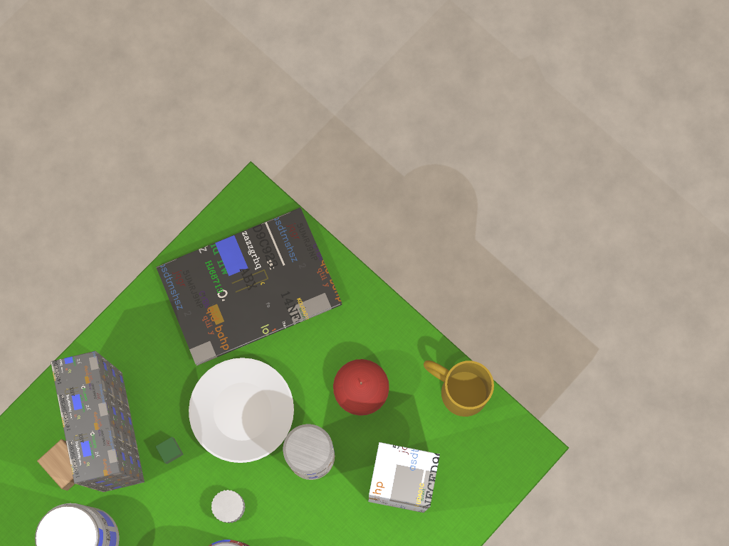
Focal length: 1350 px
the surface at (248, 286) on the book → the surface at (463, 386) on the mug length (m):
0.3
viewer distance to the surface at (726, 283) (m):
2.6
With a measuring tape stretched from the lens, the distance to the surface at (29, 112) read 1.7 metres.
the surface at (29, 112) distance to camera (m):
1.7
